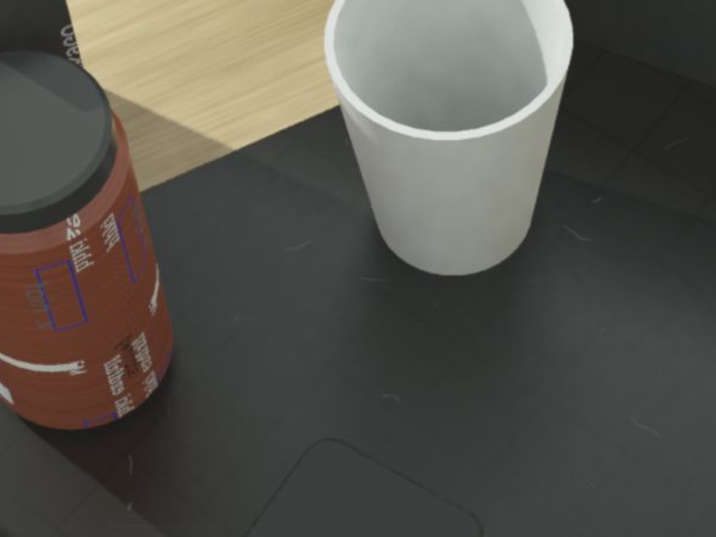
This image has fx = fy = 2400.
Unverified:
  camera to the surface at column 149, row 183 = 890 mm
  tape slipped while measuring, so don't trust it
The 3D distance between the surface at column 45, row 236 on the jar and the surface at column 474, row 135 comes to 142 mm.
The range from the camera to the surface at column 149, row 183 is 891 mm.
